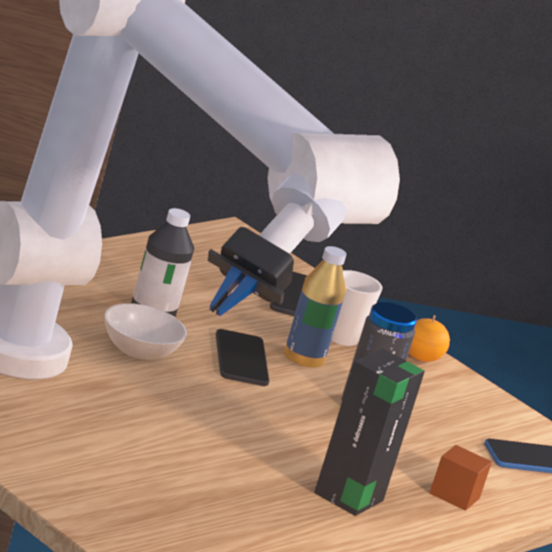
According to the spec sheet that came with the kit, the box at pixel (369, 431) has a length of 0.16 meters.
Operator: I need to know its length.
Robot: 0.16 meters
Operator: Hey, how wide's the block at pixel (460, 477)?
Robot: 0.05 meters
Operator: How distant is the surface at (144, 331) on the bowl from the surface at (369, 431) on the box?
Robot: 0.36 meters
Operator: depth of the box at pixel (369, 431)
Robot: 2.68 meters
